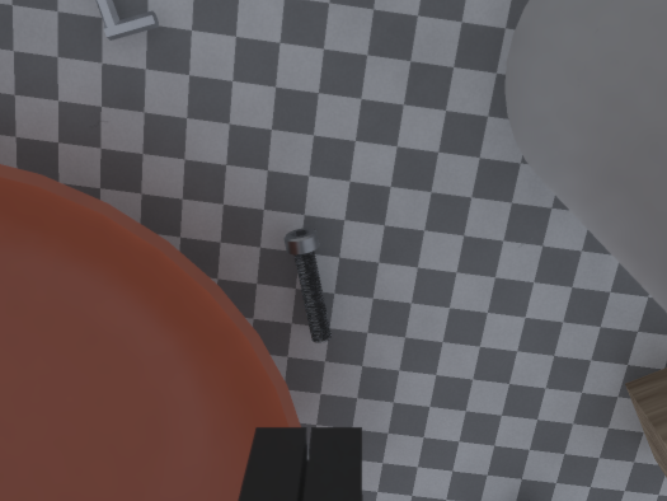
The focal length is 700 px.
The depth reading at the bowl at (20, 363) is 21 cm.
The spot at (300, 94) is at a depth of 18.3 cm.
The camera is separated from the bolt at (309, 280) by 19.4 cm.
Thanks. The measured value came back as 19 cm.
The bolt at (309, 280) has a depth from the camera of 19 cm.
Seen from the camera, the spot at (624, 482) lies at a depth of 21.9 cm.
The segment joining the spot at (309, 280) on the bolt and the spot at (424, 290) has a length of 3.4 cm.
